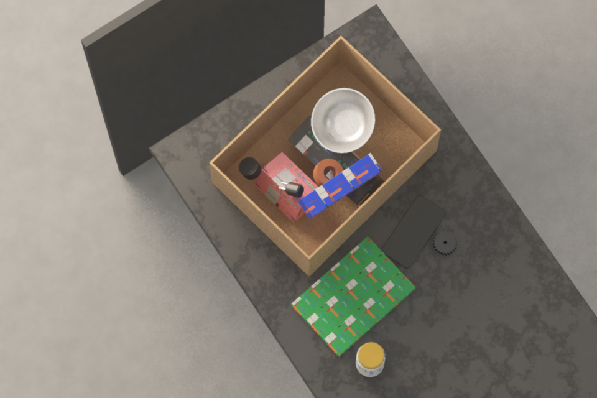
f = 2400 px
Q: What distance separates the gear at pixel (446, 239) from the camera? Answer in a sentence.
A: It's roughly 17.1 feet from the lens.
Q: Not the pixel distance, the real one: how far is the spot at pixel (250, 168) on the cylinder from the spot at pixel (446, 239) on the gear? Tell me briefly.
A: About 1.5 feet apart.
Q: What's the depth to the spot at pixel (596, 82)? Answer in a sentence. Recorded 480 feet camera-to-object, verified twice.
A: It looks closer to 20.6 feet, so I'd double-check that 480 feet.
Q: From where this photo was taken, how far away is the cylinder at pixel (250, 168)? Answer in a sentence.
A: It's 17 feet away.
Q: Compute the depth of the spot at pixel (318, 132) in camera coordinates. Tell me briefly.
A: About 17 feet from the camera.
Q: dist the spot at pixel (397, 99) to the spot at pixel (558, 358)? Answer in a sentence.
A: I'd say 2.2 feet.
